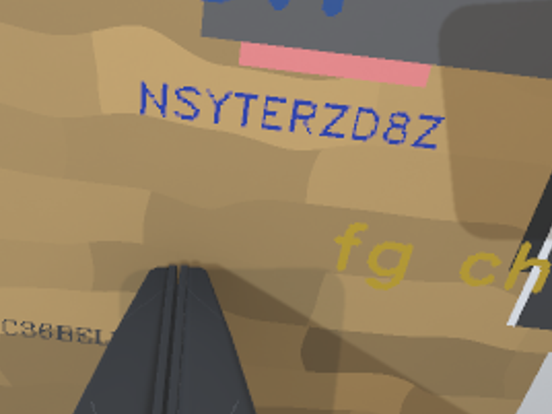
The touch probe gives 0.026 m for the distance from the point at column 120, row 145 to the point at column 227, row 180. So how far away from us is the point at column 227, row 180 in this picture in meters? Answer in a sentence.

The camera sees the point at column 227, row 180 at a depth of 0.125 m.

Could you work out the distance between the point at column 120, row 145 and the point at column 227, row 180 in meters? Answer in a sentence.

The Euclidean distance from the point at column 120, row 145 to the point at column 227, row 180 measures 0.026 m.

